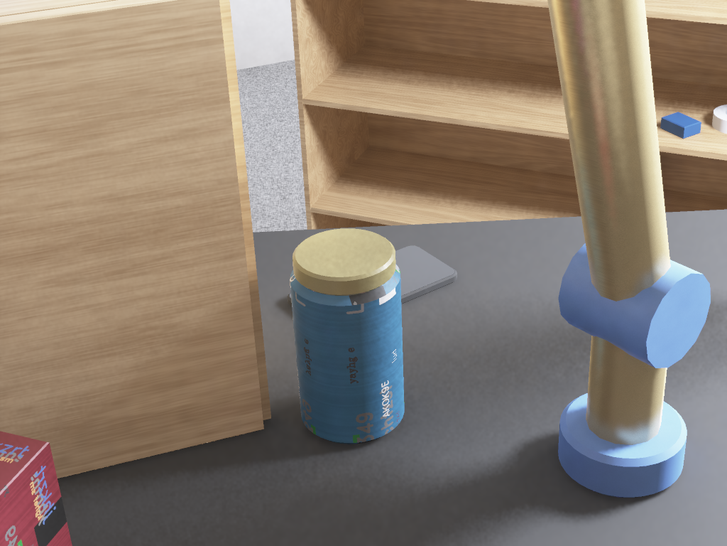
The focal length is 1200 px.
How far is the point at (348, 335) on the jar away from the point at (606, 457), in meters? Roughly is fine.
0.2

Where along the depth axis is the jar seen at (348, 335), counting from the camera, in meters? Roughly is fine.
0.84

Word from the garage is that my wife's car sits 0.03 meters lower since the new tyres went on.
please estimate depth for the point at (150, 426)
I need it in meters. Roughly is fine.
0.88

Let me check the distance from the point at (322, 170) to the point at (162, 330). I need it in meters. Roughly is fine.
1.13

